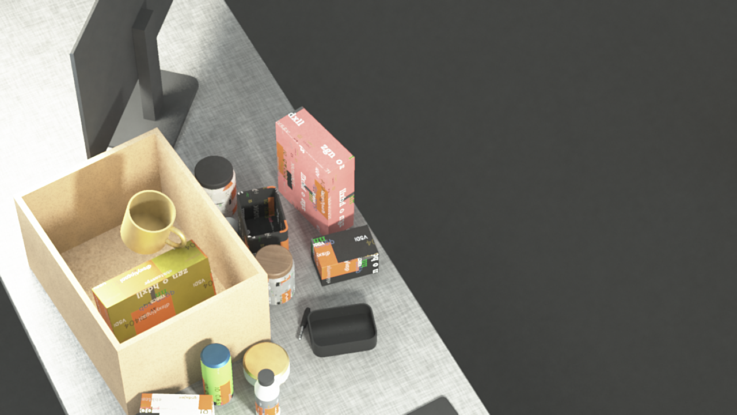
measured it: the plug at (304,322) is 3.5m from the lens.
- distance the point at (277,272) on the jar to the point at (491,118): 1.7m
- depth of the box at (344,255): 3.5m
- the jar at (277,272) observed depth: 3.5m
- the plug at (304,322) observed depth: 3.5m
